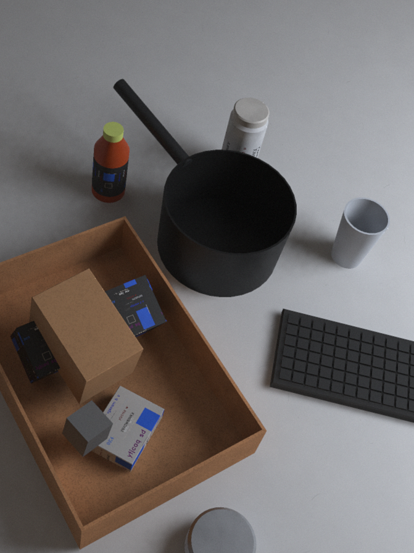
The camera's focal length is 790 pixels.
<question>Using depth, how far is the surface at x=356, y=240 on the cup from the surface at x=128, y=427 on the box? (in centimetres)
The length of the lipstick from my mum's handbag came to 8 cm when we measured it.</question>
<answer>45 cm</answer>
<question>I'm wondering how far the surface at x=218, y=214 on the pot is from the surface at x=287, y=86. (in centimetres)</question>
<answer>36 cm</answer>
